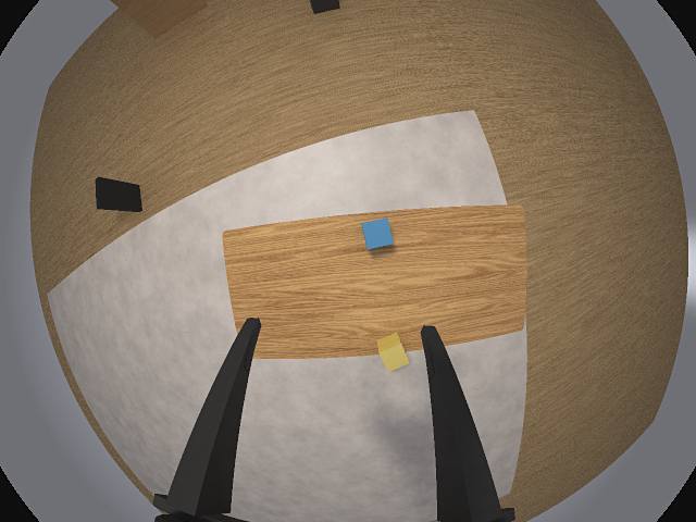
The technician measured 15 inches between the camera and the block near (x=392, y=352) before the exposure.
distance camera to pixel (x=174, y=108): 49 inches
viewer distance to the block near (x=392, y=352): 15 inches
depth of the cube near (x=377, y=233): 15 inches
